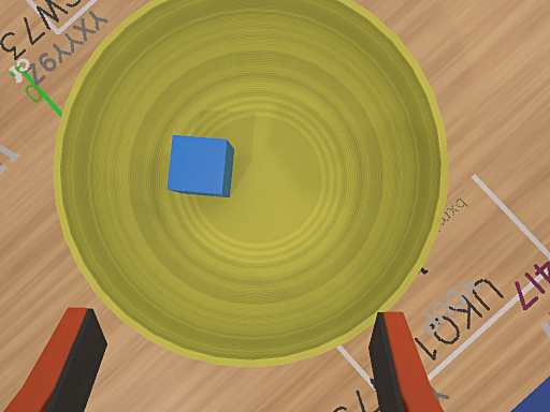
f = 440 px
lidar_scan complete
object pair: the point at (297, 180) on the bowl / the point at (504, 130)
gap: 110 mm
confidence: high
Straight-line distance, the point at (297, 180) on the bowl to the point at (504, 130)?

110 mm

